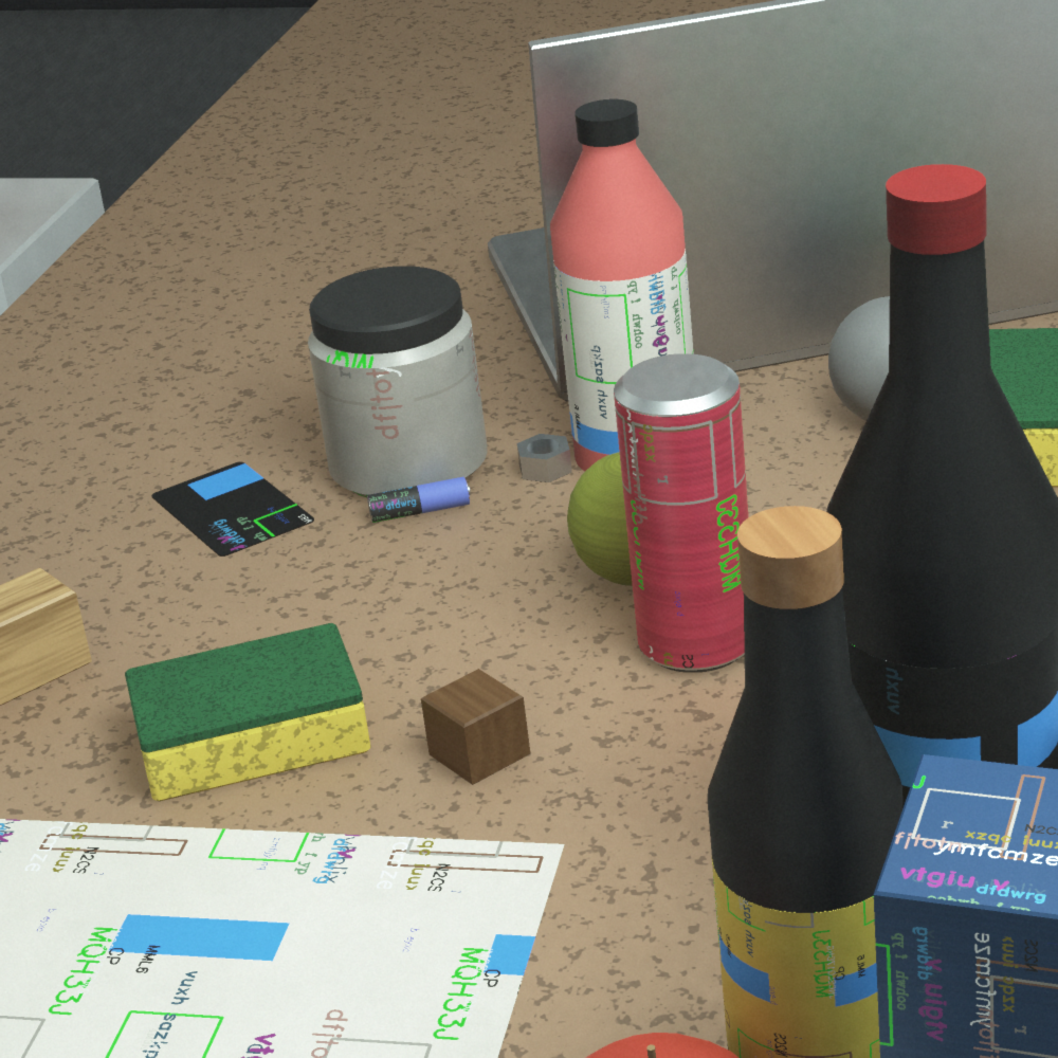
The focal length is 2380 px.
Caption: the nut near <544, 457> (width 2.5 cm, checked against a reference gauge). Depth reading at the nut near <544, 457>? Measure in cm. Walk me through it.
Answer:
Real span ~ 2.5 cm (as stated)
Opposite edges: (518, 460), (569, 455)
Apparent span = sqrt((569 - 518)**2 + (460 - 455)**2) = 51 px
Depth = focal length * real span / apparent span = 2380 * 2.5 / 51 = 116.7 cm
